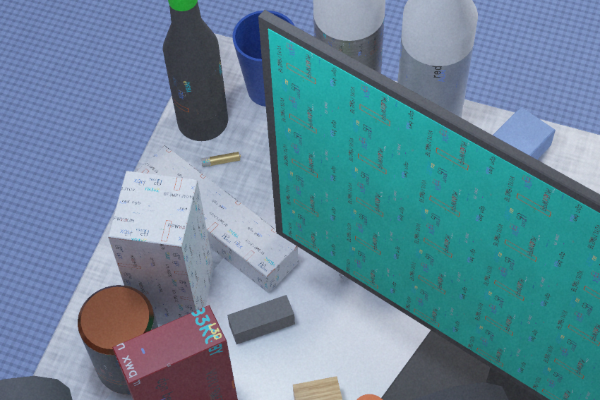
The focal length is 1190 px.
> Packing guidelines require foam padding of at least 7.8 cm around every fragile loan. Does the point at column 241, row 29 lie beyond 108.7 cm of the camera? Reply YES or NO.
YES
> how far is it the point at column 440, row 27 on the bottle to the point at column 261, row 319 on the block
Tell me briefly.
That's roughly 34.8 cm.
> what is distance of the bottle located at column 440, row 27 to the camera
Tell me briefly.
It's about 119.1 cm away.
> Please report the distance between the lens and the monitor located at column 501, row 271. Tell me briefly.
94.7 cm from the camera.
